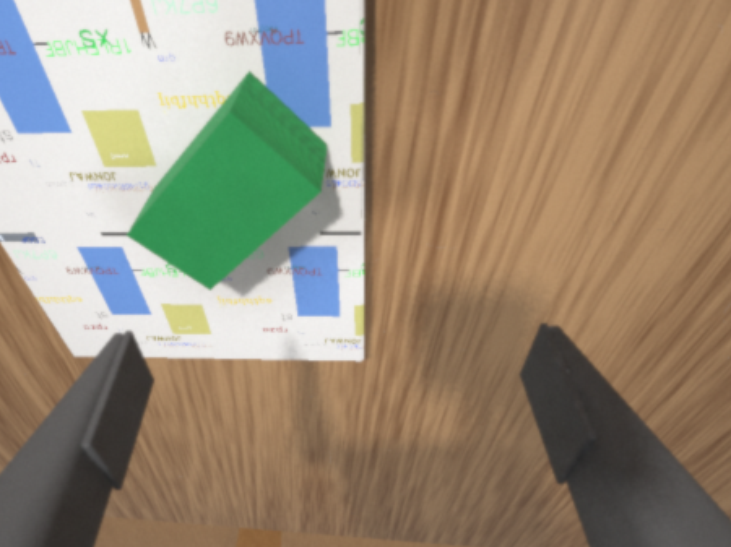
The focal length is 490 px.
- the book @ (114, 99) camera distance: 173 mm
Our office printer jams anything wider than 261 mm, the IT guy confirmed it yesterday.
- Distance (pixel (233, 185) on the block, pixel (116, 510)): 467 mm
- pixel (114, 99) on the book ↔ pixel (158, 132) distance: 17 mm
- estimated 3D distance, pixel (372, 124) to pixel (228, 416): 243 mm
